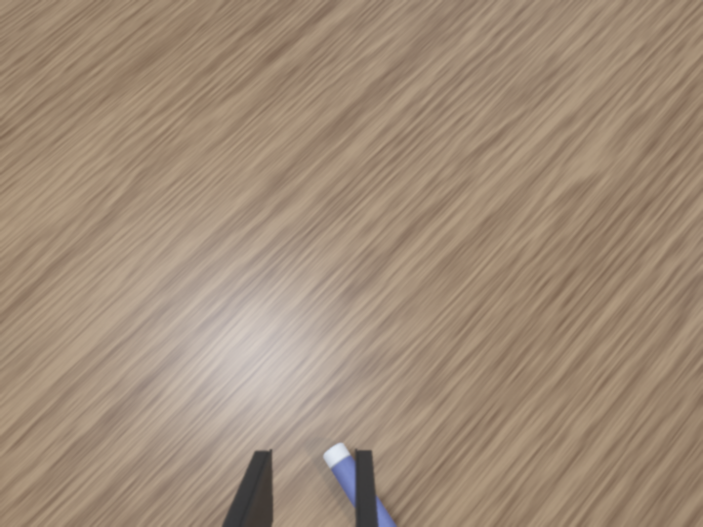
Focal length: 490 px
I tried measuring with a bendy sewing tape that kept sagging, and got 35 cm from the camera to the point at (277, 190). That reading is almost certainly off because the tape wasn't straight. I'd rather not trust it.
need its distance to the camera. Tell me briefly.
42.5 cm.

